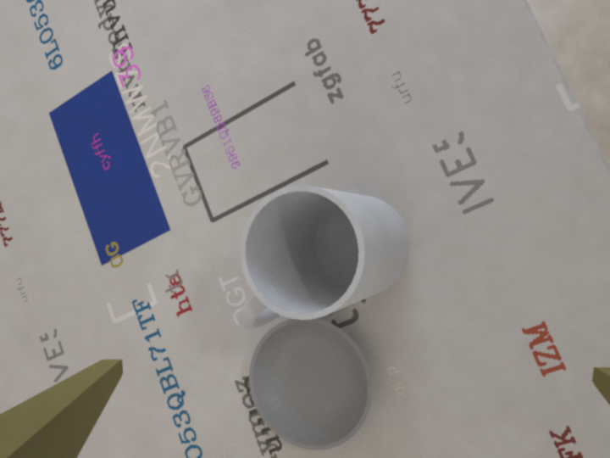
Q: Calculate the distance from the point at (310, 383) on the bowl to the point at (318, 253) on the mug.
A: 3.5 inches
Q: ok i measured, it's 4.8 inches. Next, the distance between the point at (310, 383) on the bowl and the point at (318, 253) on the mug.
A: 4.8 inches
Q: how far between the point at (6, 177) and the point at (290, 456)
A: 18.2 inches
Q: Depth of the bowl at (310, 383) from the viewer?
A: 21 inches
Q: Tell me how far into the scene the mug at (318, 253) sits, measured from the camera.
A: 20.9 inches
